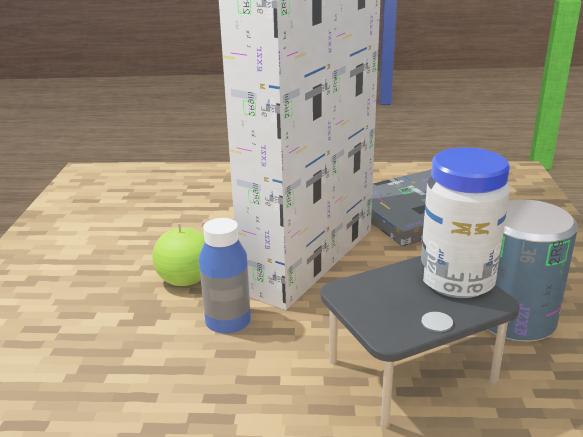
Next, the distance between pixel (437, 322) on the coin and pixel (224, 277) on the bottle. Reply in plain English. 19.2 cm
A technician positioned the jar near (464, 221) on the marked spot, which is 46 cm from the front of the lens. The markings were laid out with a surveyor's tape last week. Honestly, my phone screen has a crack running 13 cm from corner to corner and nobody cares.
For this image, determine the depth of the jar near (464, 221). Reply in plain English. It's 46 cm away.
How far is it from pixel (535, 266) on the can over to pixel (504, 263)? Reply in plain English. It comes to 2.5 cm.
